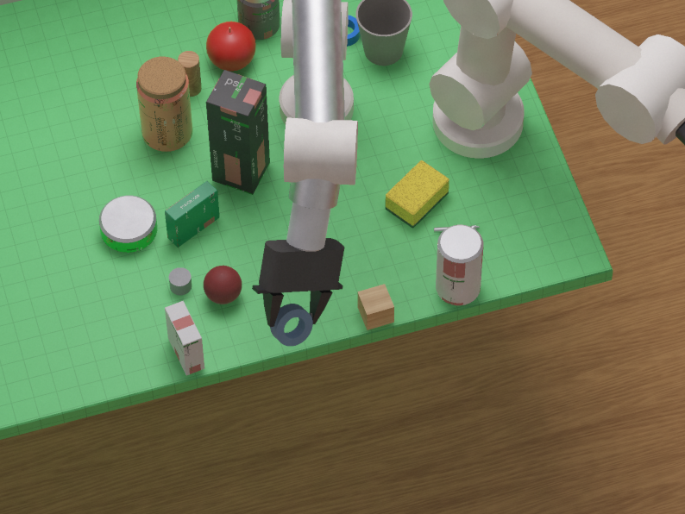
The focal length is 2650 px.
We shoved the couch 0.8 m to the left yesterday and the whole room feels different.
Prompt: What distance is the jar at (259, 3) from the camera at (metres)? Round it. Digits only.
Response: 4.1

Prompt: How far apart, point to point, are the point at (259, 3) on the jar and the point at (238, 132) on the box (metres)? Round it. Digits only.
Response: 0.3

